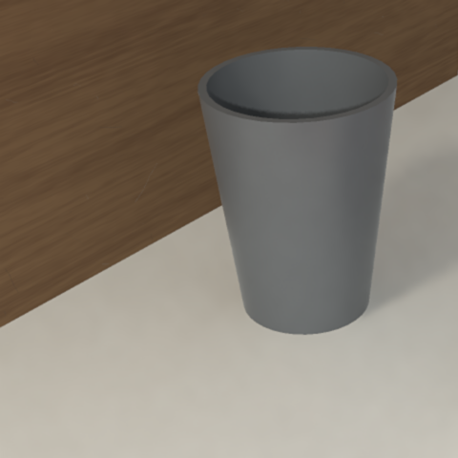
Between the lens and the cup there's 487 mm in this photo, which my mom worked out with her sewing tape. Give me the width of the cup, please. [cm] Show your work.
Depth = 48.7 cm (your figure)
Edge pixels: (222, 206), (384, 172)
Size in the image = √((384 − 222)² + (206 − 172)²) = 166 px
Focal length ≈ 1170 px
Actual size = depth × size in the image / focal length = 48.7 × 166 / 1170 = 6.9 cm
